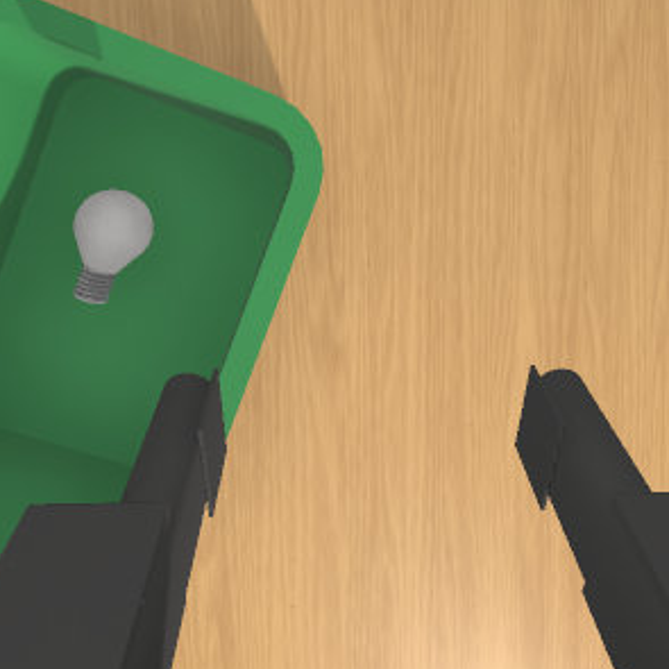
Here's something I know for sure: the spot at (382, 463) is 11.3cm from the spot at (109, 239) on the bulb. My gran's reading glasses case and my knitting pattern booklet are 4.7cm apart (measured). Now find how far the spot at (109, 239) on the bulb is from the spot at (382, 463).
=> 11.3cm
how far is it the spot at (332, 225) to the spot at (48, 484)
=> 10.8cm
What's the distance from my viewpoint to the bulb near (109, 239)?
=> 14.8cm
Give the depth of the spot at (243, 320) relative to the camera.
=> 12.2cm
